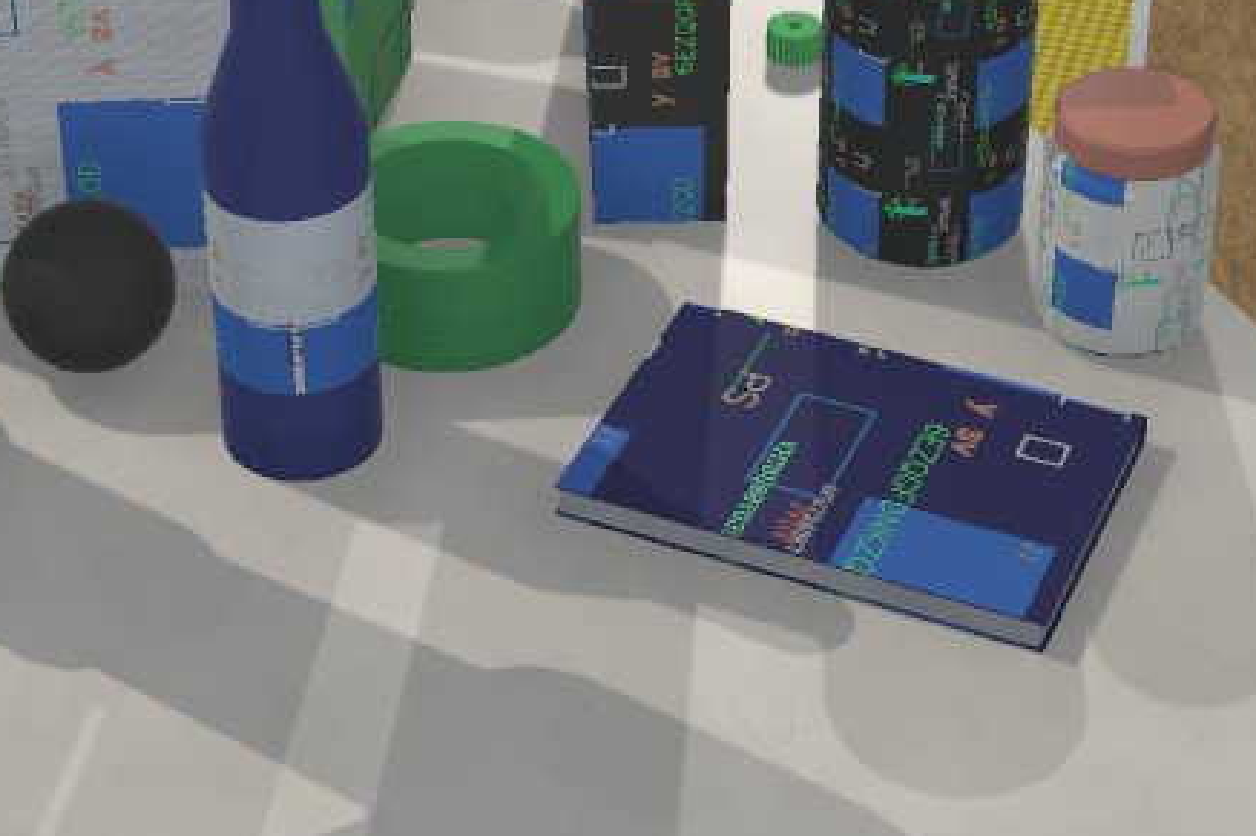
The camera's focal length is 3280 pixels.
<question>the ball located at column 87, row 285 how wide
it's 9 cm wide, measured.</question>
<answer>9 cm</answer>
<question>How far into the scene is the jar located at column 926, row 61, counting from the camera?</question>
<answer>The depth is 172.1 cm.</answer>
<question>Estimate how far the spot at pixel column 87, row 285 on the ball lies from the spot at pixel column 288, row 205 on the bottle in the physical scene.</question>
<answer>Straight line: 16.4 cm.</answer>
